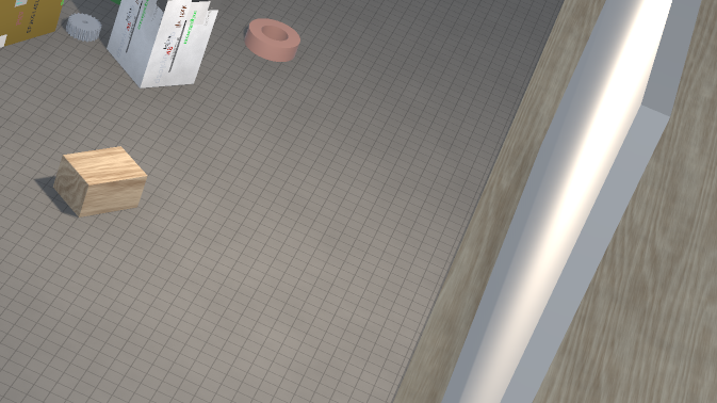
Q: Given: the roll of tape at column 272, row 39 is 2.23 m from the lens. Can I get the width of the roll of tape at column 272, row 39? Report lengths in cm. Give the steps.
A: Depth = 223.0 cm, as given
Endpoints: (248, 31), (297, 49)
Size in pixels = sqrt((297 - 248)^2 + (49 - 31)^2) = 52 px
Focal length: about 1980 px
Real size = depth * size in pixels / focal length = 223.0 * 52 / 1980 = 5.9 cm
